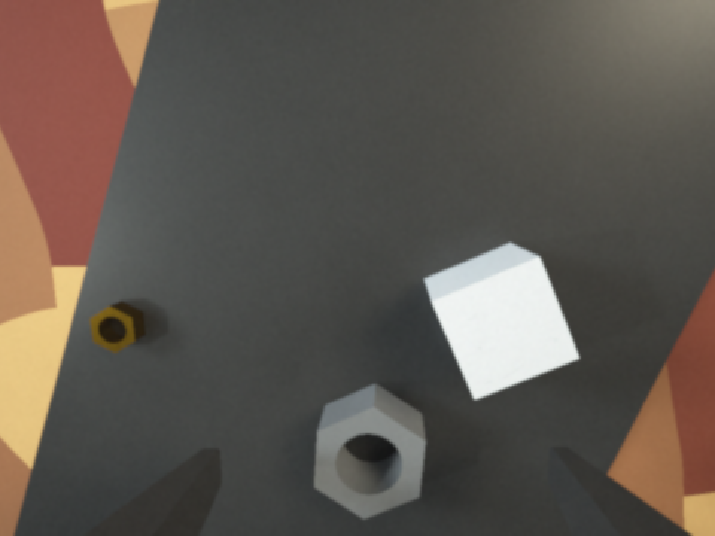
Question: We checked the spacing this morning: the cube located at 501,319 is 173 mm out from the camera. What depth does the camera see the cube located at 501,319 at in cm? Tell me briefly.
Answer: 17.3 cm, going by the figure you gave.

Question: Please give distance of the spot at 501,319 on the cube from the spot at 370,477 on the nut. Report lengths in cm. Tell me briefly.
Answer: 10.5 cm

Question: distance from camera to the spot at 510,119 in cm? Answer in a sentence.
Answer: The depth is 20.1 cm.

